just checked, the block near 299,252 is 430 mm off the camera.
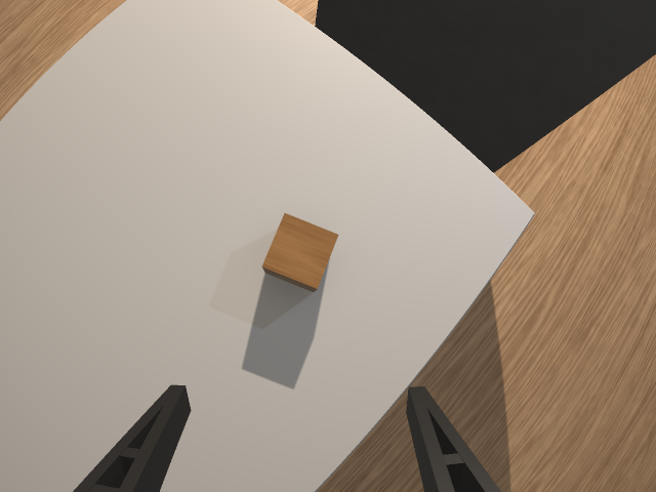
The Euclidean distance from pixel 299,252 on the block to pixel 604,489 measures 1602 mm.
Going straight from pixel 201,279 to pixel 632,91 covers 1977 mm.
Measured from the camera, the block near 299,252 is 430 mm away.
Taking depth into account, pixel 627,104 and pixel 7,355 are 2163 mm apart.
